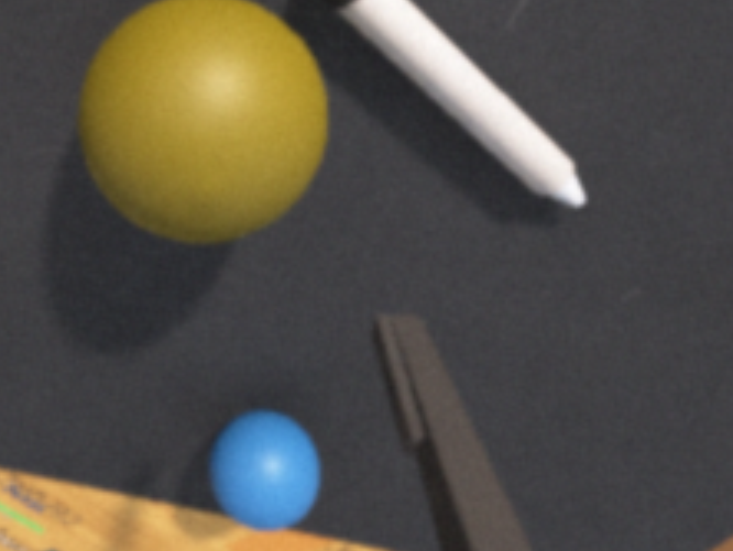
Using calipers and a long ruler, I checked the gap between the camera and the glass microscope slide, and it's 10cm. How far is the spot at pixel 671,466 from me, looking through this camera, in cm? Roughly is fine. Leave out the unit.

37

